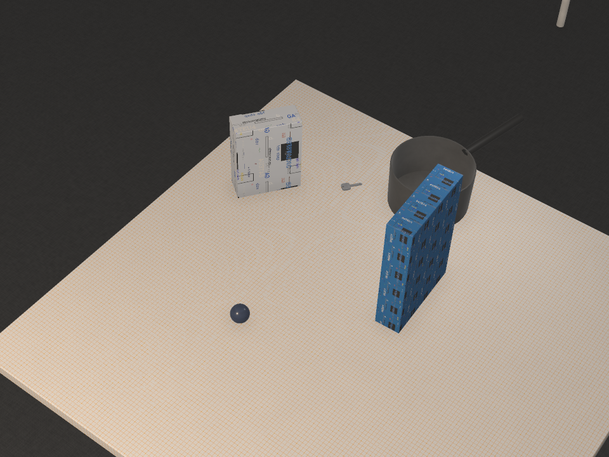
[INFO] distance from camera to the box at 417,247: 2.19 m
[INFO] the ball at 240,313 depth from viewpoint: 2.34 m
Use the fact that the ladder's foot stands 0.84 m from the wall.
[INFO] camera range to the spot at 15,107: 3.73 m
